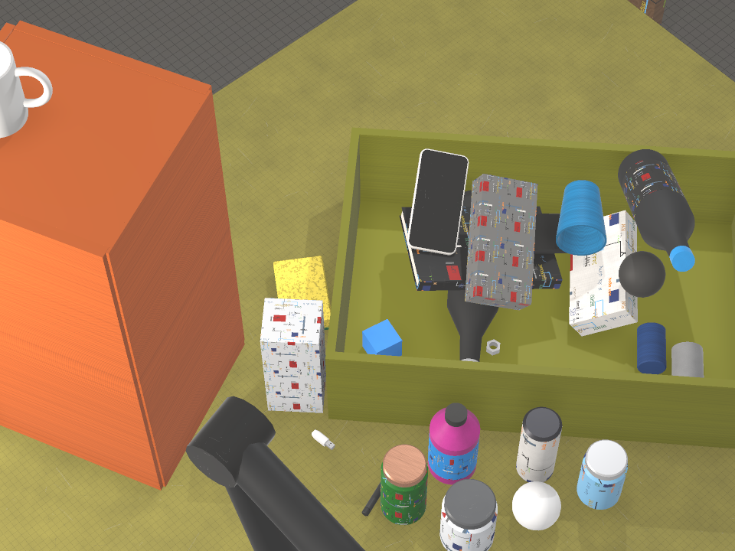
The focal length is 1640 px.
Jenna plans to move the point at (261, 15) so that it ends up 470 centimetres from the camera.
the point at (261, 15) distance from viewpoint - 403 centimetres.
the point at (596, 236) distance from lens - 241 centimetres.
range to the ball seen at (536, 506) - 221 centimetres.
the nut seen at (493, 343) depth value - 241 centimetres.
